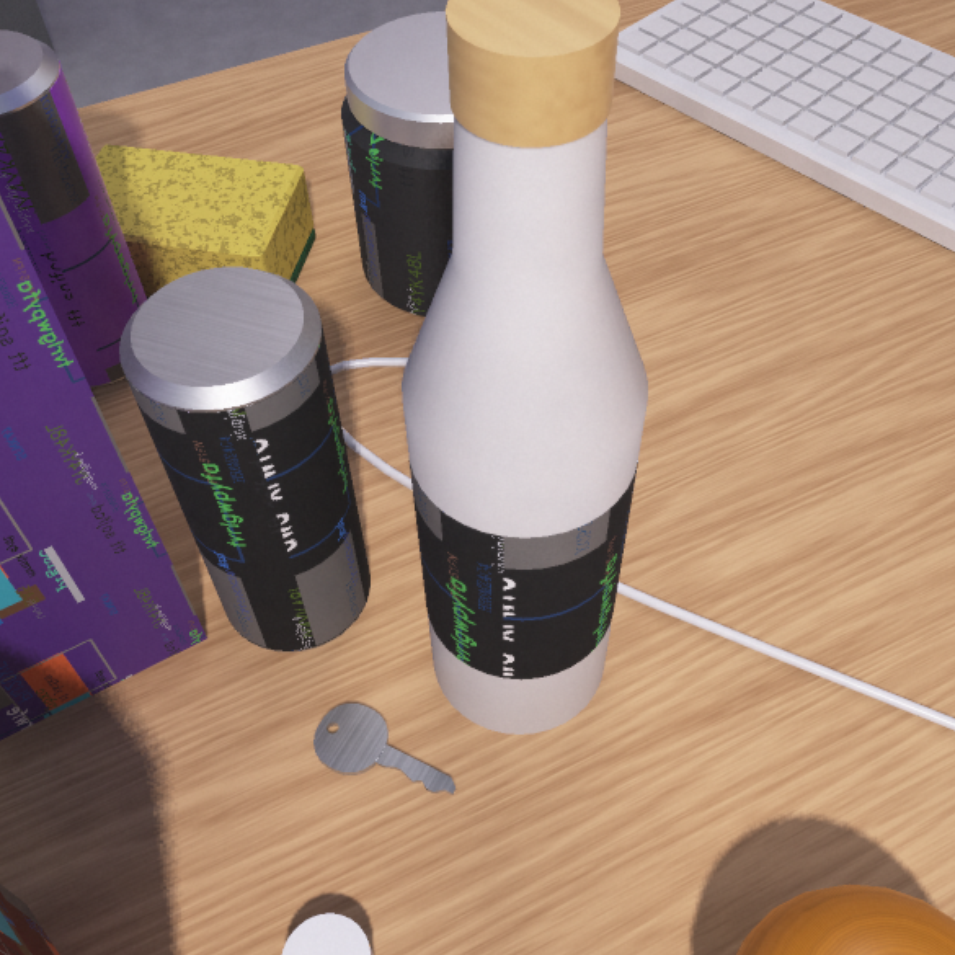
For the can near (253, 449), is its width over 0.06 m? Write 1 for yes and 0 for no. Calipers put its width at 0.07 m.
1
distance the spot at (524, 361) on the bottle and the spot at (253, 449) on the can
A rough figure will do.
Approximately 0.12 m
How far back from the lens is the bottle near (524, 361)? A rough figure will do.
Approximately 0.3 m
